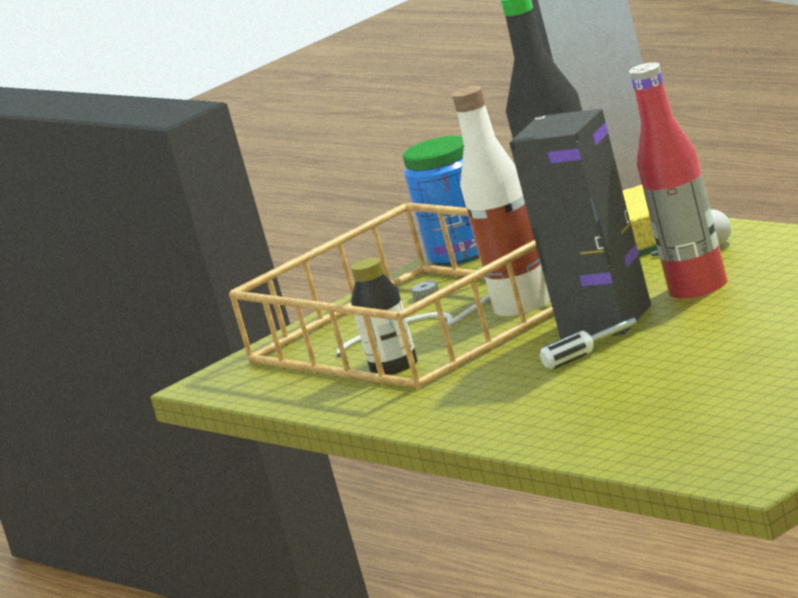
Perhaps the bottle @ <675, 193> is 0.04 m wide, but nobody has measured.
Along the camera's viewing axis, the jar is 3.65 m out.
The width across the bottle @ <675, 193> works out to 0.06 m.
